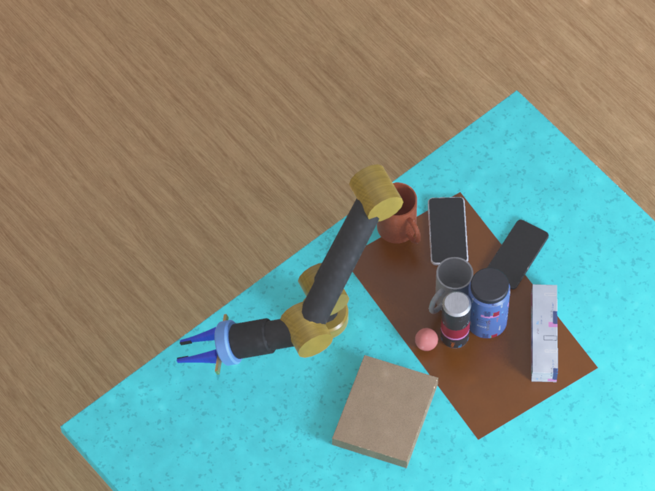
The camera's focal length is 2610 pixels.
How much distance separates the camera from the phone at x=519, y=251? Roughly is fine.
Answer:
The phone at x=519, y=251 sits about 5 m away.
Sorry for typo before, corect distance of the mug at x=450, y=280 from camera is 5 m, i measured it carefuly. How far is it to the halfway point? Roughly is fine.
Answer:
Going by the figure you gave, it's 2.5 m.
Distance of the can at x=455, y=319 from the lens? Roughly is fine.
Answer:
4.8 m.
